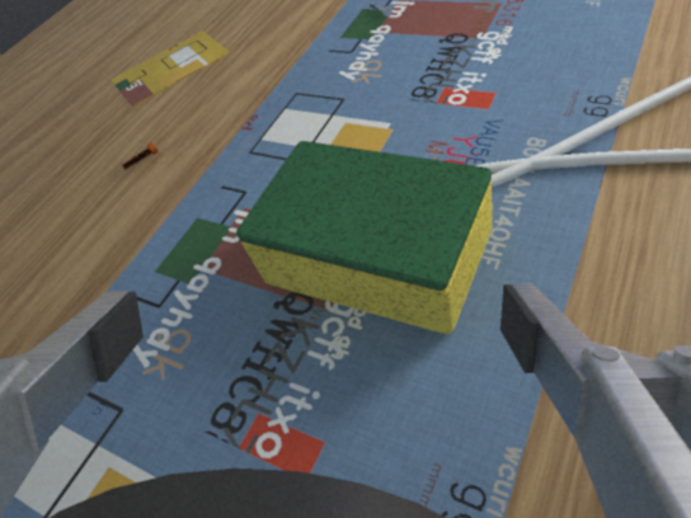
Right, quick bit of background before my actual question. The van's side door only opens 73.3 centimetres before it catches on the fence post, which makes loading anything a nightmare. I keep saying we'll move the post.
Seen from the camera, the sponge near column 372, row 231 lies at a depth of 21.4 centimetres.
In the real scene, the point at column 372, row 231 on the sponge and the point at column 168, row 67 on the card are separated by 29.2 centimetres, point to point.
